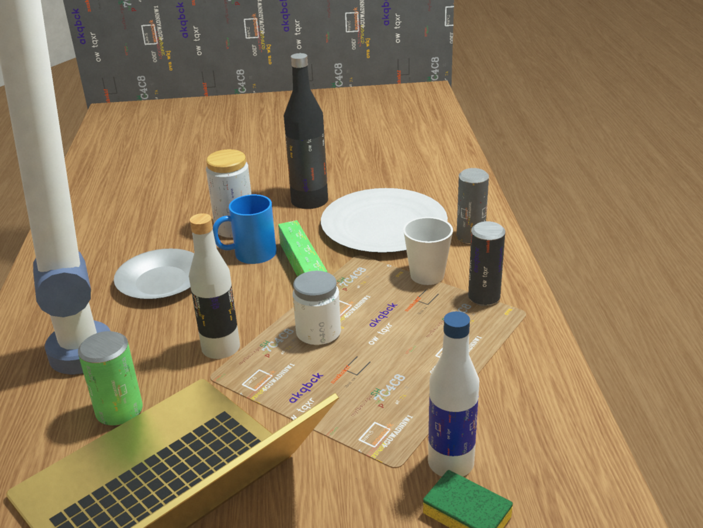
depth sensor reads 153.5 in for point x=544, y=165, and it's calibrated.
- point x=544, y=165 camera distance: 153.5 in.
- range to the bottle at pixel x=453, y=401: 46.6 in.
